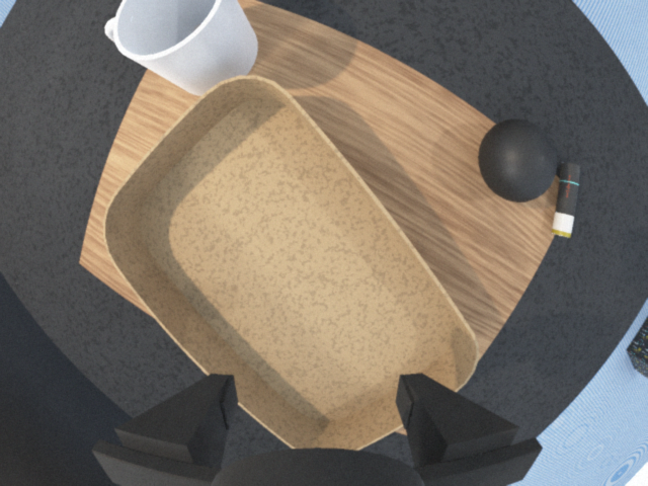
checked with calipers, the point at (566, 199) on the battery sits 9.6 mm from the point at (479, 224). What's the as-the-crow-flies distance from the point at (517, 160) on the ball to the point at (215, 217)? 24 centimetres.
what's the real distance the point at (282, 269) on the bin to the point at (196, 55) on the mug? 17.8 centimetres.
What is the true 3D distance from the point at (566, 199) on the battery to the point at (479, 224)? 9.6 mm can't be right. It looks like about 9.6 centimetres.
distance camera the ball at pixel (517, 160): 17.5 centimetres.
